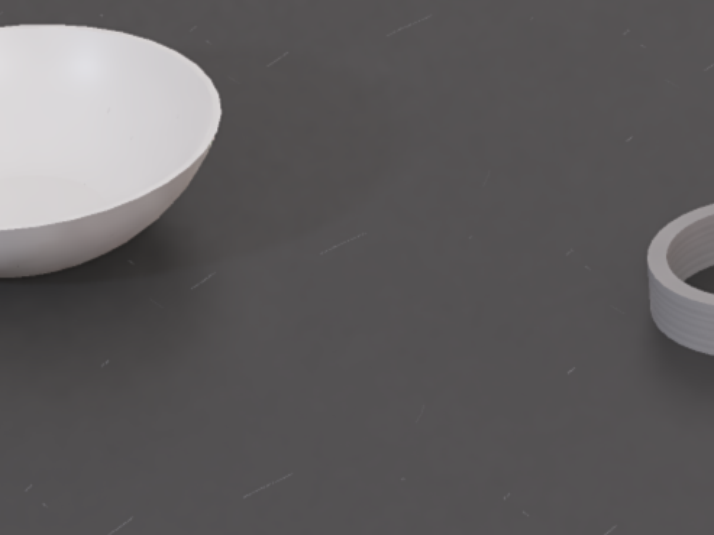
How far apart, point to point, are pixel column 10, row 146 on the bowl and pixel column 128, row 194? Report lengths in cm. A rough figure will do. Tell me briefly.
Around 7 cm, point to point.
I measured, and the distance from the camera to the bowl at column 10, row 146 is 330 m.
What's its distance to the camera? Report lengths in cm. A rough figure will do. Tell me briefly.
About 332 cm, going by the photo. Is 330 m a typo?
